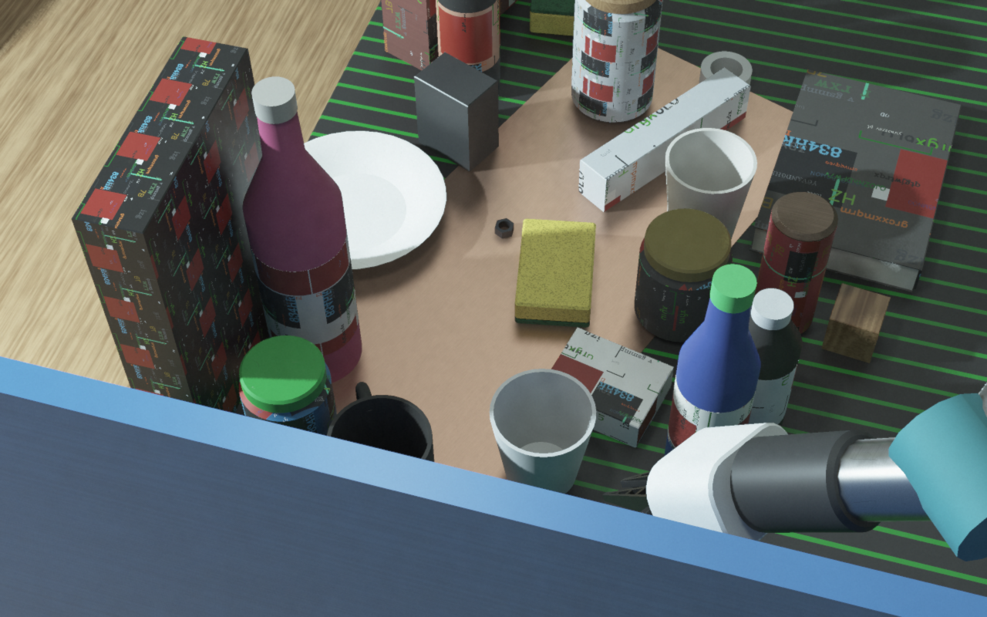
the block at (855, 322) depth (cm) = 122.3
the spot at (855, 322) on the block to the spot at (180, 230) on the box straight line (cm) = 55.9
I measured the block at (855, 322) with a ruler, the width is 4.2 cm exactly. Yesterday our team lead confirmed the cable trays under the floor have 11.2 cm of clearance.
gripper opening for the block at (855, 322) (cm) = 4.2
